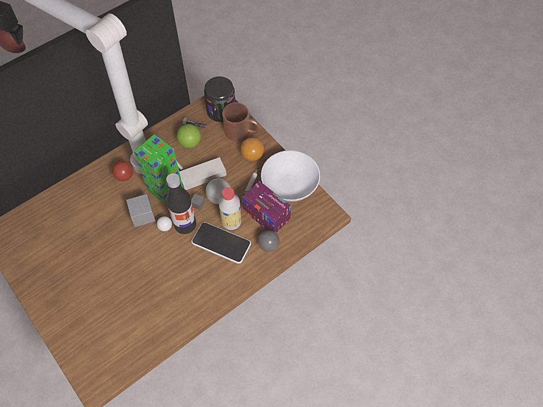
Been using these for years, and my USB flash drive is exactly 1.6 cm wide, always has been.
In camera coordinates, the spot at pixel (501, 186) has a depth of 254 cm.
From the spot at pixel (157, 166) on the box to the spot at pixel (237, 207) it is 22 cm.
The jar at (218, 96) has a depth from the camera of 165 cm.
